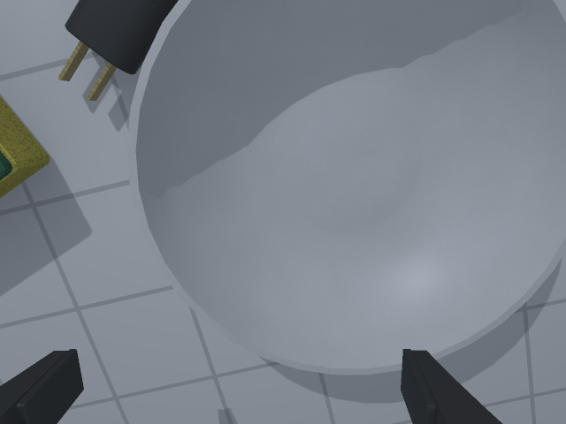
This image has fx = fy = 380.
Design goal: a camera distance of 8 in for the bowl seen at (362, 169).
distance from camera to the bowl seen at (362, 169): 7 in
